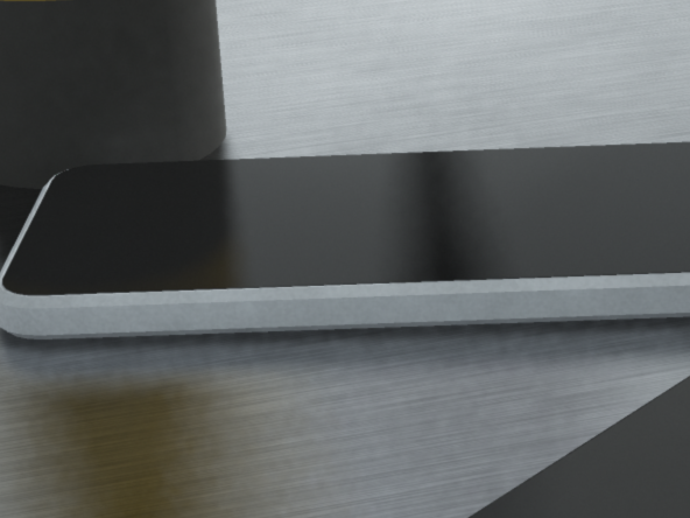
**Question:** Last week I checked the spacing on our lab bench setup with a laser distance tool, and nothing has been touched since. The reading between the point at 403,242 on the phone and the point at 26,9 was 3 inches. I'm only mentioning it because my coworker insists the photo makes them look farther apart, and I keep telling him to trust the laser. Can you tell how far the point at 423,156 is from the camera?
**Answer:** approx. 12 inches

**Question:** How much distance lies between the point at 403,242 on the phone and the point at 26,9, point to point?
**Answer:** 3 inches

